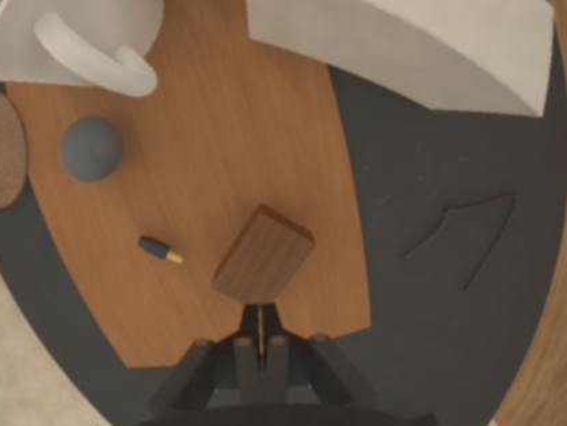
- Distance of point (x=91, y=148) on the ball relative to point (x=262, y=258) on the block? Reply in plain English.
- It's about 115 millimetres.
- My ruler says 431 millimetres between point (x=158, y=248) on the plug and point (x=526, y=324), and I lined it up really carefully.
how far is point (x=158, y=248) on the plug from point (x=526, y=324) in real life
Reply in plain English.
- From what you told me, 431 millimetres.
